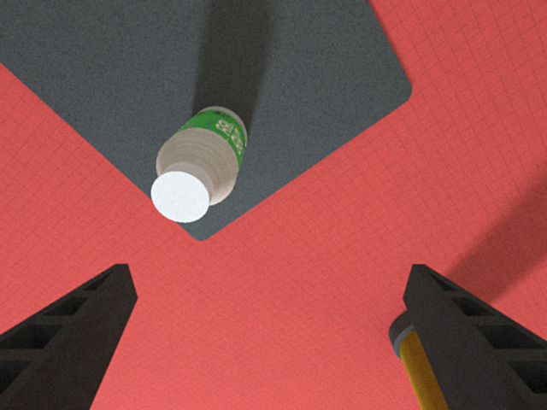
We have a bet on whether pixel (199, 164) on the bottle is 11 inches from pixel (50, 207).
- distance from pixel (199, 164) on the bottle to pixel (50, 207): 8.9 inches.
